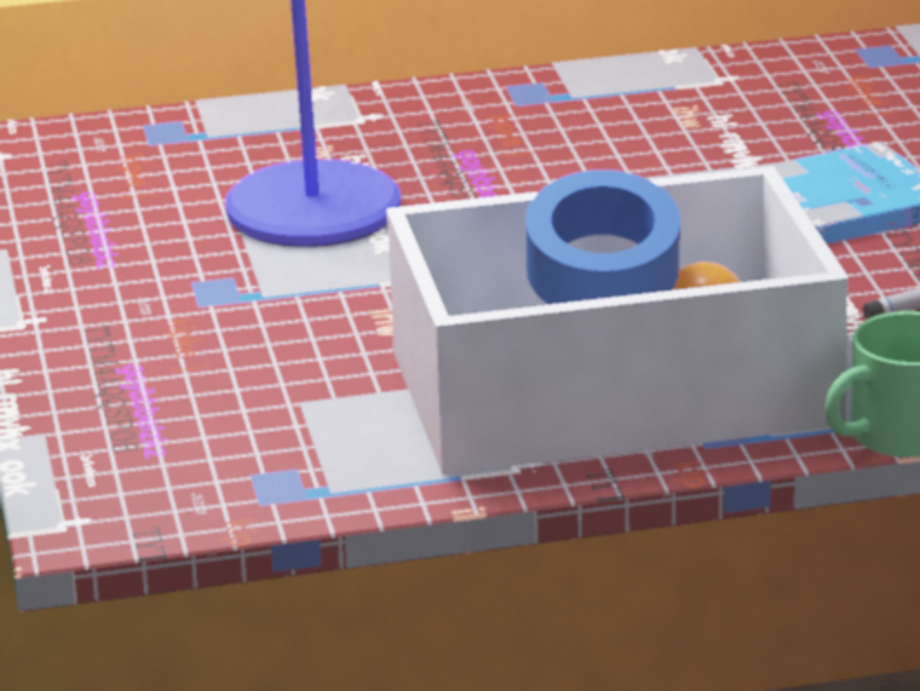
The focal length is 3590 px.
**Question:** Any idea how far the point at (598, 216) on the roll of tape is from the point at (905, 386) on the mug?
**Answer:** 0.27 meters

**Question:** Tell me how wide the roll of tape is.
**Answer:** 0.11 meters

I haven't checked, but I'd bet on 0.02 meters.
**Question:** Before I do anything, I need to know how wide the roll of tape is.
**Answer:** 0.11 meters

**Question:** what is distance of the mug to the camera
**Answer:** 2.55 meters

